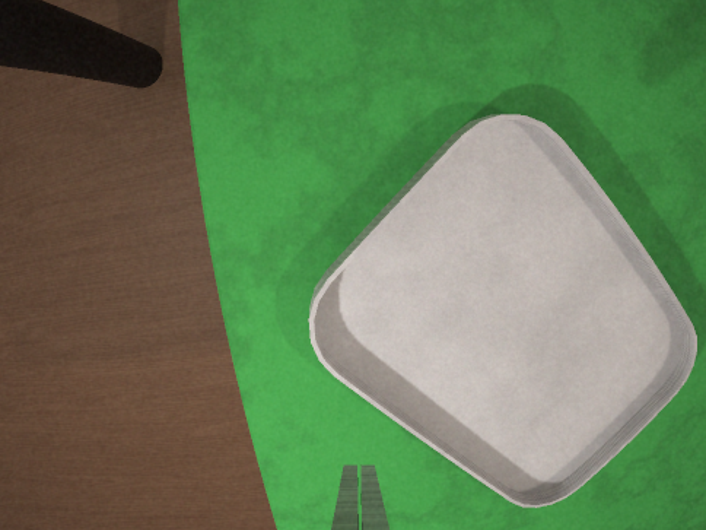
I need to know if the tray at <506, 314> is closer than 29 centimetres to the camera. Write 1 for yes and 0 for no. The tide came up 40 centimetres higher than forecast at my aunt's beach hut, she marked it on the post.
1

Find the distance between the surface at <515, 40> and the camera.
Close to 20 centimetres.

